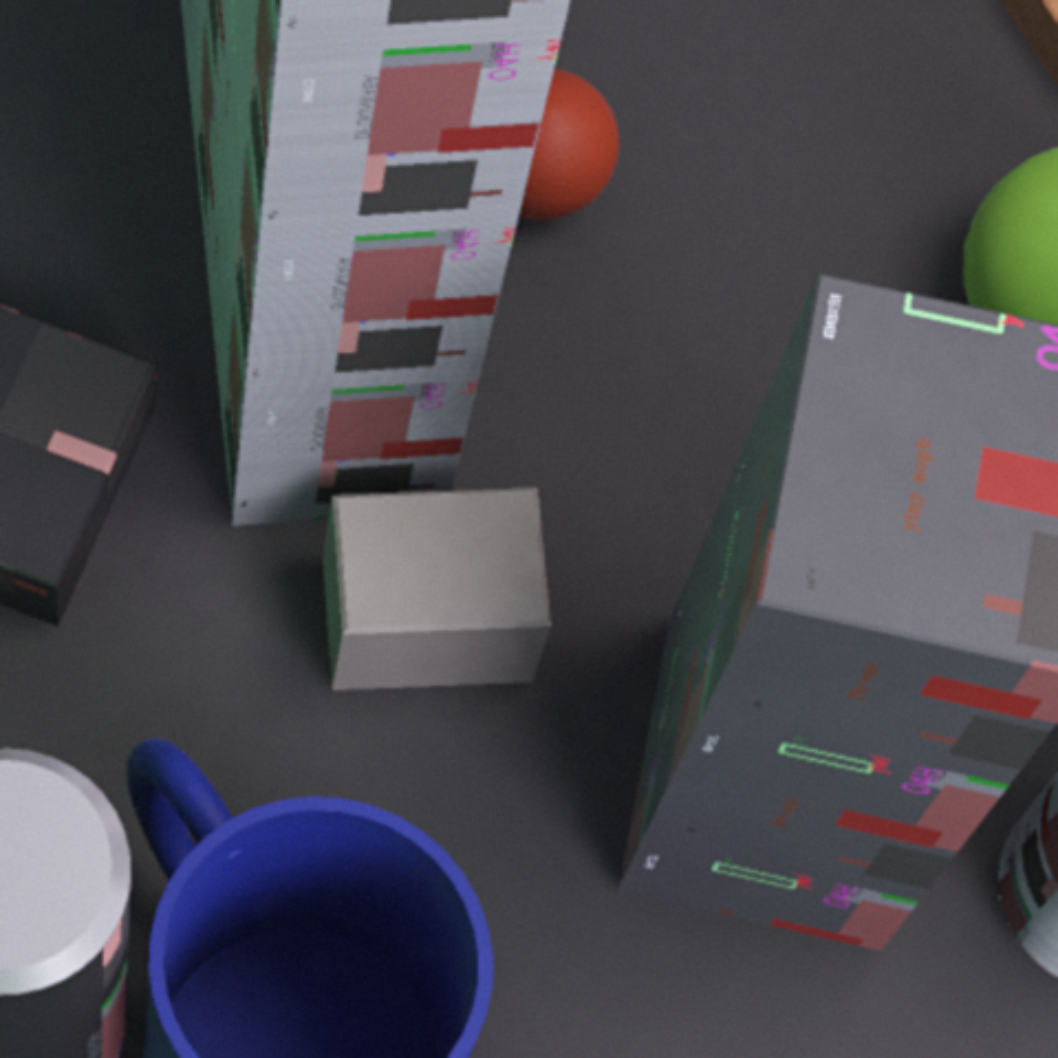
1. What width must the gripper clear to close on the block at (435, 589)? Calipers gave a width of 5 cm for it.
5 cm.
